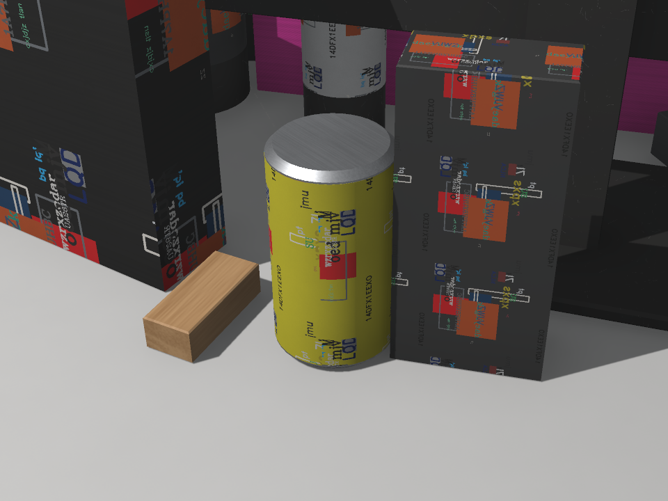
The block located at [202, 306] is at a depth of 22 in.
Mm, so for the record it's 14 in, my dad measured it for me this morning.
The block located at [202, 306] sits 14 in from the camera.
